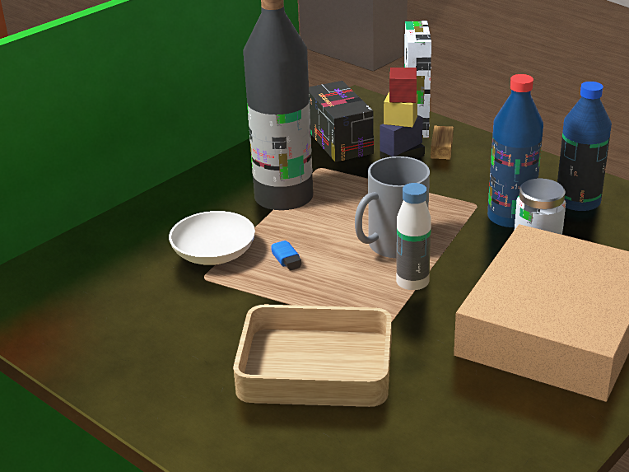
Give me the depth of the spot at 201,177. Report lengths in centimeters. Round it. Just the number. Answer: 163
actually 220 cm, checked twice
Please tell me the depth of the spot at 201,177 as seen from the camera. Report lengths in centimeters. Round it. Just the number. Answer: 220
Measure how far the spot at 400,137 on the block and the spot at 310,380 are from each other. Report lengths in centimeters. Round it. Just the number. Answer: 77
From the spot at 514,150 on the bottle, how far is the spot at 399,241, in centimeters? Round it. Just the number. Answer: 30
